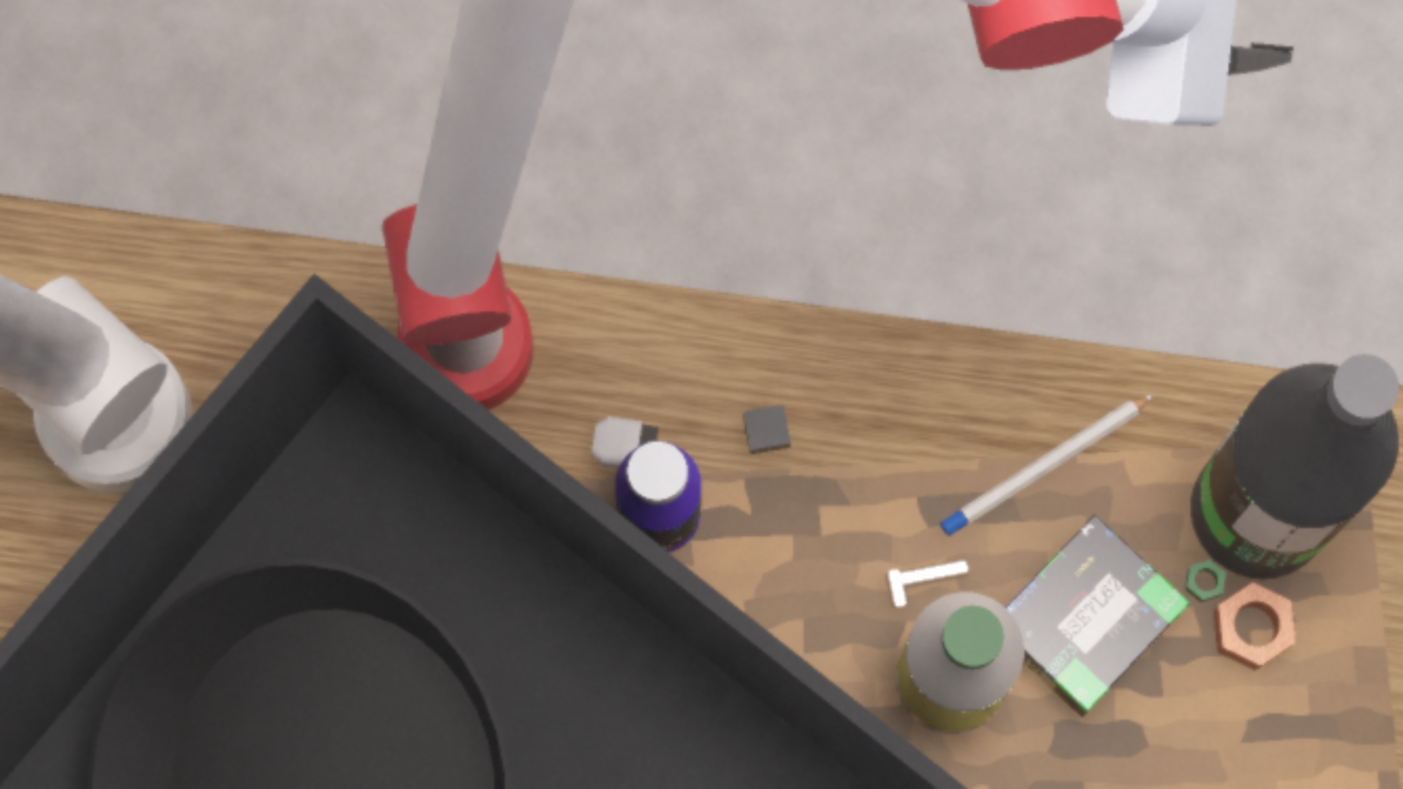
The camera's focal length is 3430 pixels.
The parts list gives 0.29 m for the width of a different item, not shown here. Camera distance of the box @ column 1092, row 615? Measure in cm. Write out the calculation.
Actual size ≈ 8.4 cm
Edge pixels: (1034, 672), (1141, 559)
Size in pixels = √((1141 - 1034)² + (672 - 559)²) = 156 px
Distance from the camera = focal length × actual size / size in pixels = 3430 × 8.4 / 156 = 184.7 cm
